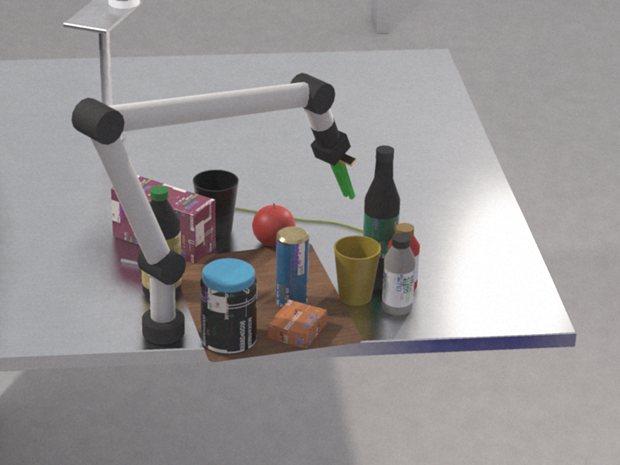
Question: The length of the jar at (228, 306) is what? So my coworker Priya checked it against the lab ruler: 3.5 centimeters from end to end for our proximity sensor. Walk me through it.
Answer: Distance ~ 254.0 cm
Opposite edges: (228, 258), (228, 354)
Size in pixels = 354 - 258 = 96 px
Focal length ~ 1610 px
Real size = distance * size in pixels / focal length = 254.0 * 96 / 1610 = 15.1 cm
